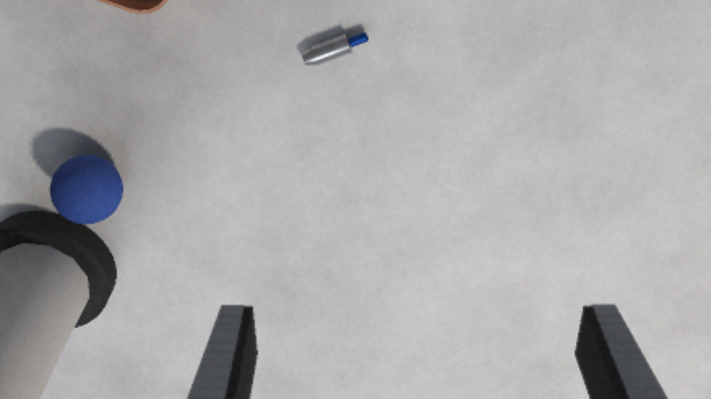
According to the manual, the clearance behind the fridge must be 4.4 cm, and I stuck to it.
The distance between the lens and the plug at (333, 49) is 41.5 cm.
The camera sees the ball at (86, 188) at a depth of 43.9 cm.
